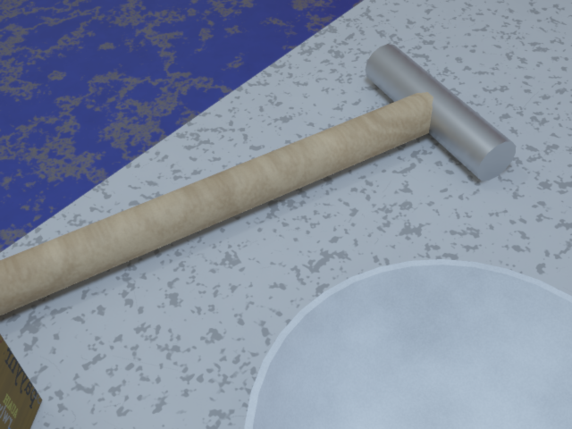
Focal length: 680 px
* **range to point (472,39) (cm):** 47.8
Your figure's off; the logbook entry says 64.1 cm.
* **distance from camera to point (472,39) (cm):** 64.1
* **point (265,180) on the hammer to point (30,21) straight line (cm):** 244.1
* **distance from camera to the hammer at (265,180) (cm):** 48.3
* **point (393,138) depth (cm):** 51.9
